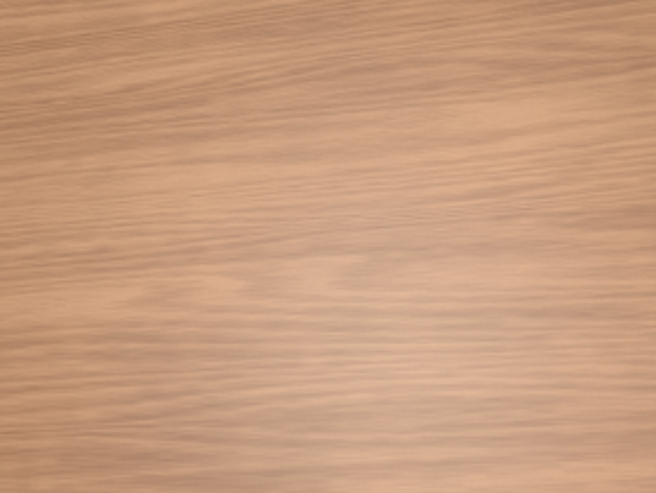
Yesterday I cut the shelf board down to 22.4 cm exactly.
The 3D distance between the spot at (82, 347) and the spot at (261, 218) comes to 6.1 cm.
